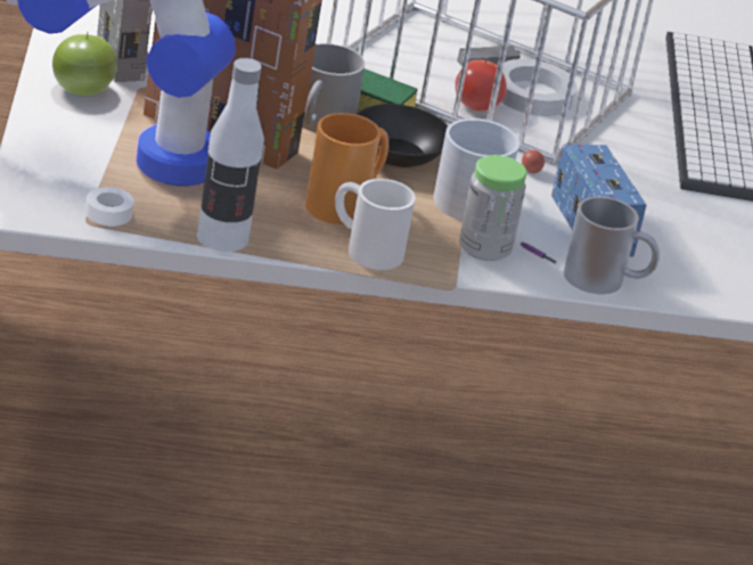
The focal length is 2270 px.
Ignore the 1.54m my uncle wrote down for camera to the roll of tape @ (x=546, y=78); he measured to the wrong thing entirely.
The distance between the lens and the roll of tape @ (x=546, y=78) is 3.13m.
